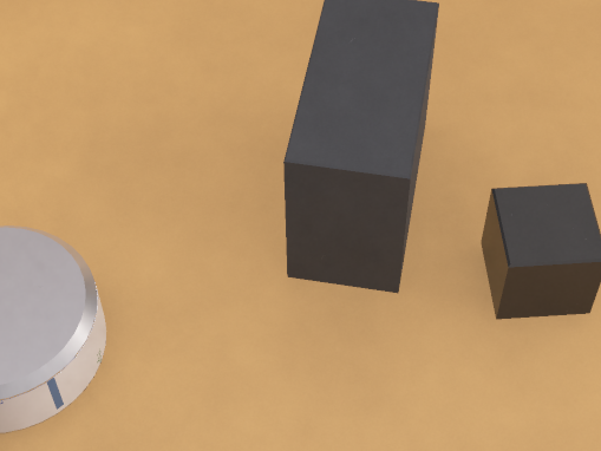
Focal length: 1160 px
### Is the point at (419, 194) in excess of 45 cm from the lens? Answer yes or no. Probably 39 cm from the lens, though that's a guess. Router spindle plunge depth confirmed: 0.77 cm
Yes.

